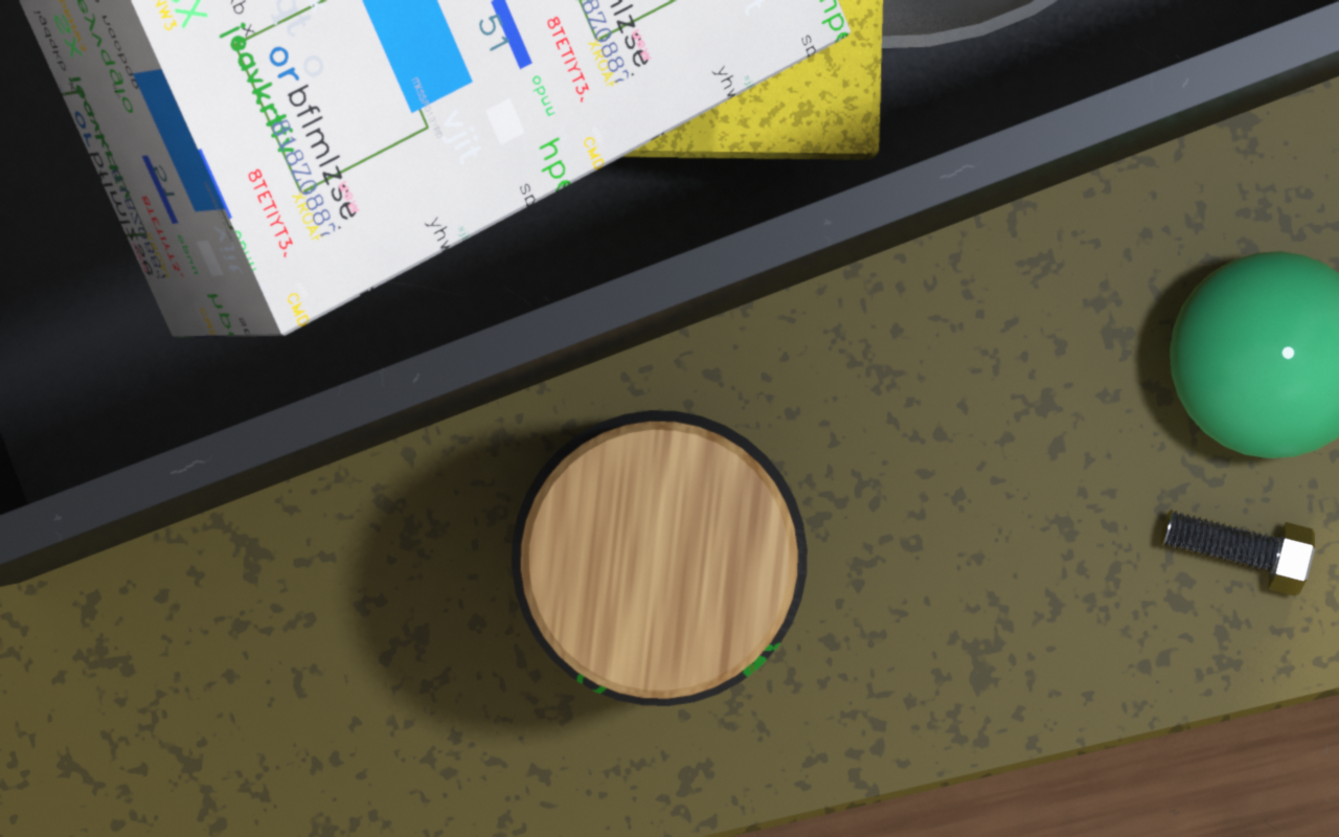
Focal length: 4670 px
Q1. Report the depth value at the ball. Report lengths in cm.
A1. It's 116.2 cm away.

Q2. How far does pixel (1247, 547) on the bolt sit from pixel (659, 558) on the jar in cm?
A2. 18 cm or so.

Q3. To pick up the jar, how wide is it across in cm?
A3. My estimate is 7.1 cm.

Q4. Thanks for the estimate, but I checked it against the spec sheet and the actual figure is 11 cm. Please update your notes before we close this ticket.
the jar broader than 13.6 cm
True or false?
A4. False

